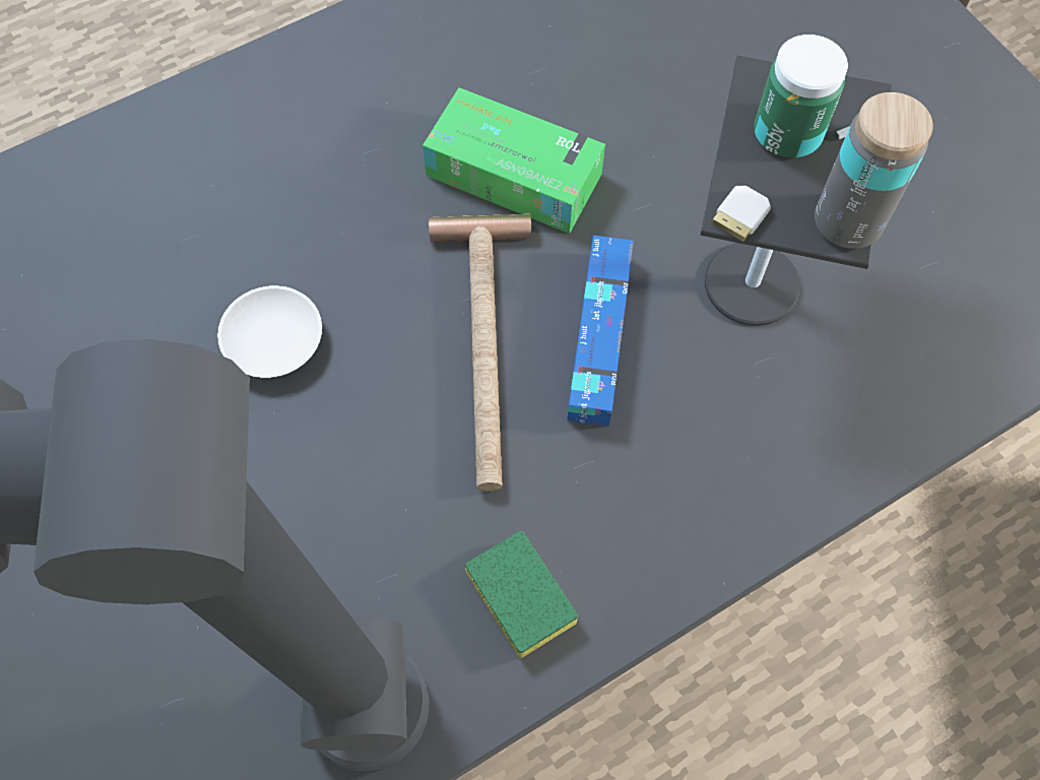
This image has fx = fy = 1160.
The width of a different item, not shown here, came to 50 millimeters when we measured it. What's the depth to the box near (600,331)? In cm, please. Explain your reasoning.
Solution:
Actual span: about 4.2 cm
Endpoints: (579, 327), (621, 333)
Span in the image = sqrt((621 - 579)^2 + (333 - 327)^2) = 42 px
Distance = focal length * actual span / span in the image = 1160 * 4.2 / 42 = 116.0 cm
